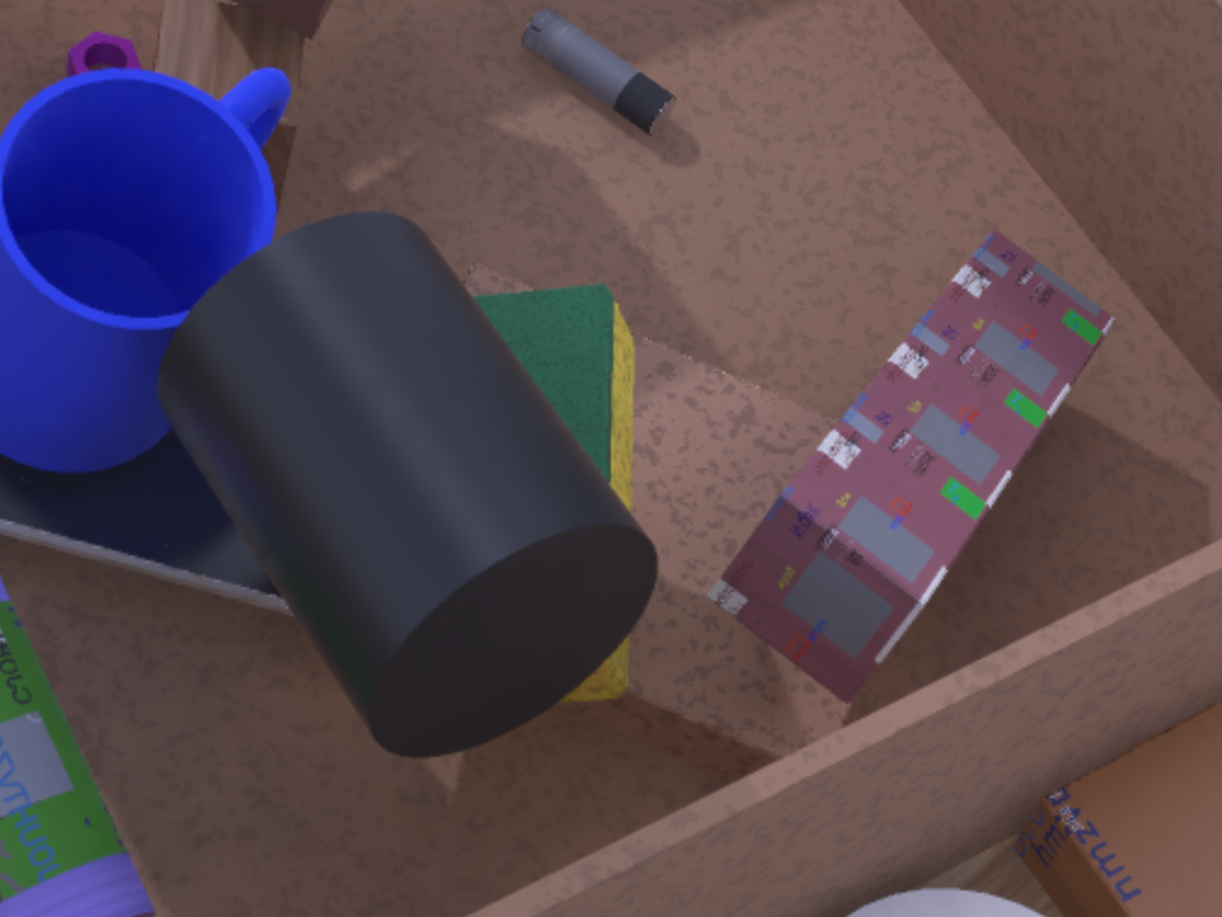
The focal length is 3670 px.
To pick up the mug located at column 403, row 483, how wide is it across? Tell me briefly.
Somewhere near 7.4 cm.
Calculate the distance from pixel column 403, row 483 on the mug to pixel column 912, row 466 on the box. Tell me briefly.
roughly 17.9 cm
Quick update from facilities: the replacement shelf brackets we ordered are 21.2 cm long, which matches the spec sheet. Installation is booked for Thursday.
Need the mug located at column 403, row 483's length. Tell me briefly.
Roughly 12.6 cm.
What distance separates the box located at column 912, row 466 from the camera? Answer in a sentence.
It's 95 cm away.
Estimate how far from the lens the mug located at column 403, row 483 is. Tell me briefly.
Approximately 82.2 cm.
